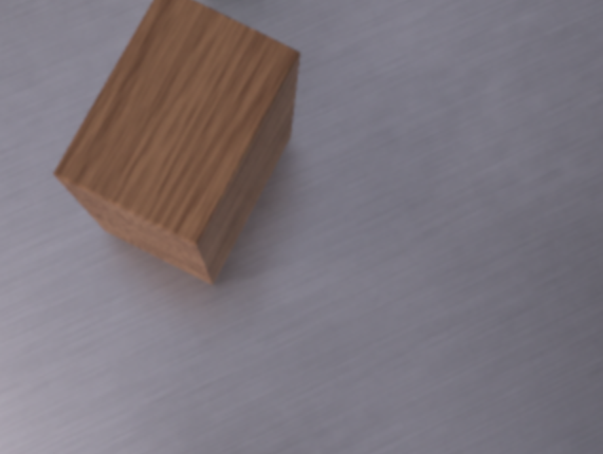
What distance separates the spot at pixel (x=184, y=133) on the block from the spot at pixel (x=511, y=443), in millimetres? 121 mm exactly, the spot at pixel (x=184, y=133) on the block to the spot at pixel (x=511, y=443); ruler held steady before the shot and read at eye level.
121 mm.

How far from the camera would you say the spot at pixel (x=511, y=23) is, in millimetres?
214 mm.

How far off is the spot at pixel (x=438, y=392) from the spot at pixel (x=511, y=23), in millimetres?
114 mm.

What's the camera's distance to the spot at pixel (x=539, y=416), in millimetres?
184 mm.

